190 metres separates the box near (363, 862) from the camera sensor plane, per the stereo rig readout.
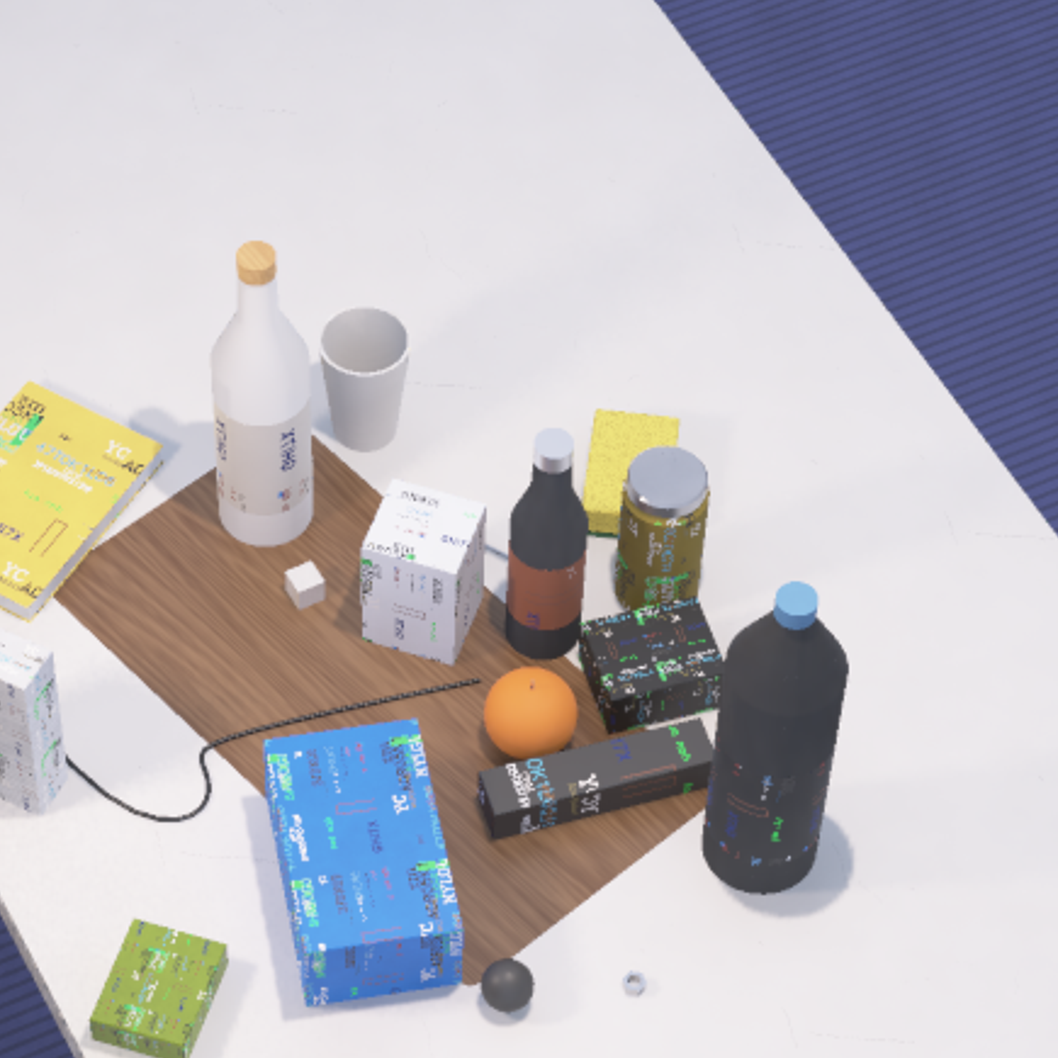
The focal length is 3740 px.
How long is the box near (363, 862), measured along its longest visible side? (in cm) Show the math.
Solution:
190 metres can't be right, so I'll go by the picture.
Distance from the camera ≈ 277.4 cm
Edge pixels: (339, 731), (389, 994)
Span in the image = sqrt((389 - 339)^2 + (994 - 731)^2) = 268 px
Actual span = distance from the camera * span in the image / focal length = 277.4 * 268 / 3740 = 19.9 cm
